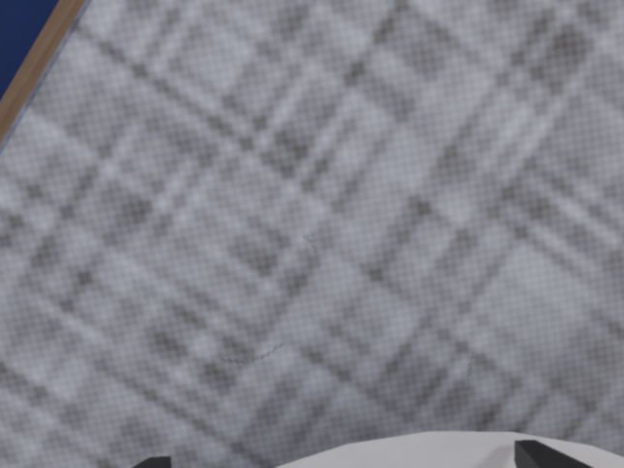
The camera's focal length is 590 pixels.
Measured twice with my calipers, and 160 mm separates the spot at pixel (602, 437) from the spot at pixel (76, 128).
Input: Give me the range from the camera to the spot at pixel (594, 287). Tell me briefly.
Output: Seen from the camera, the spot at pixel (594, 287) lies at a depth of 151 mm.
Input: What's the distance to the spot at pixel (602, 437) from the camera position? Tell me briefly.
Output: Relative to the camera, the spot at pixel (602, 437) sits at a depth of 159 mm.
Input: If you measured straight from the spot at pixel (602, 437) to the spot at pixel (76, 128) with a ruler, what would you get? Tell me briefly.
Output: Between the spot at pixel (602, 437) and the spot at pixel (76, 128), the distance is 160 mm.
